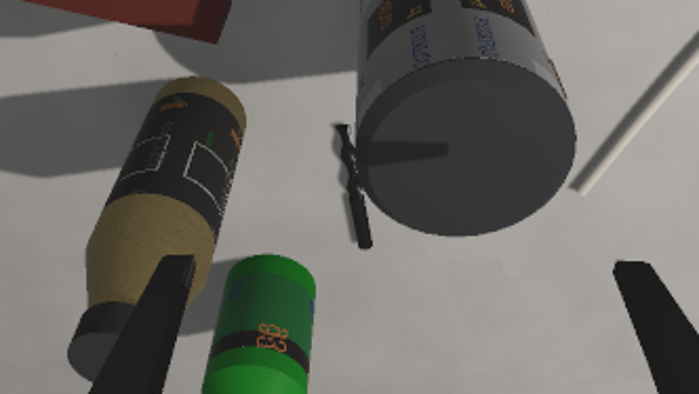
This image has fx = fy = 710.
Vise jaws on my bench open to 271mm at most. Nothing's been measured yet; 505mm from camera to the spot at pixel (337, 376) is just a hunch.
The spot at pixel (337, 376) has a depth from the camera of 478mm.
